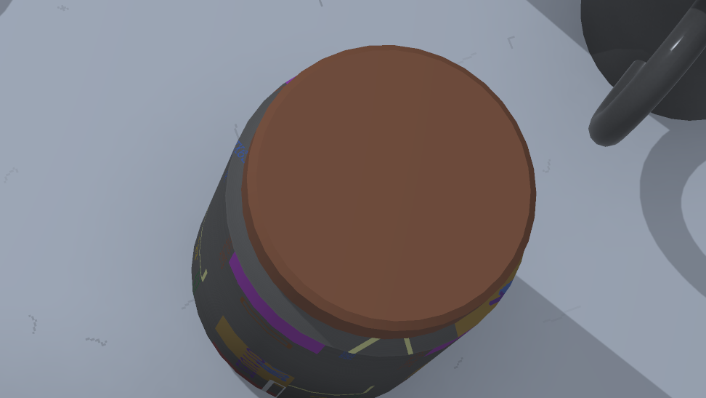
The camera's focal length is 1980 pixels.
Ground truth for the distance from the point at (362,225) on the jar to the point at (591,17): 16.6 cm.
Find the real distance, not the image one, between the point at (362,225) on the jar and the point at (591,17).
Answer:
16.6 cm
